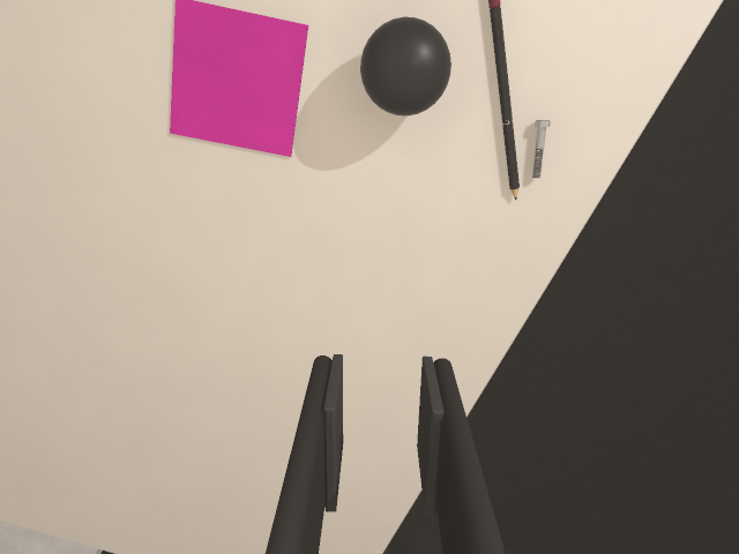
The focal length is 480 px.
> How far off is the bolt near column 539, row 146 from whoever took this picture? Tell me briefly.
The bolt near column 539, row 146 sits about 339 millimeters away.
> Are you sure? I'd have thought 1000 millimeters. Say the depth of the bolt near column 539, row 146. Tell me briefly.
Looks like 339 millimeters.
